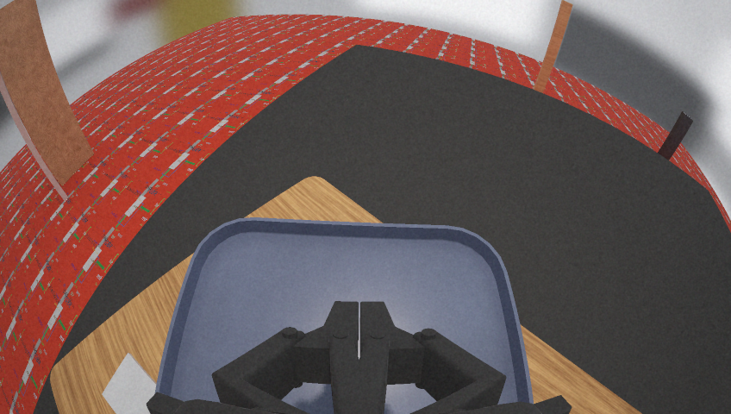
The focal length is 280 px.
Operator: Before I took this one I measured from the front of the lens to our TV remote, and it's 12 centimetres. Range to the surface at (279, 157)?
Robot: ~28.2 centimetres
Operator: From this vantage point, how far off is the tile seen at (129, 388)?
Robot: ~11.4 centimetres
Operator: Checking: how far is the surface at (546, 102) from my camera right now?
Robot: ~45.9 centimetres
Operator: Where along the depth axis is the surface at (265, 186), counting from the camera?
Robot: ~25.2 centimetres
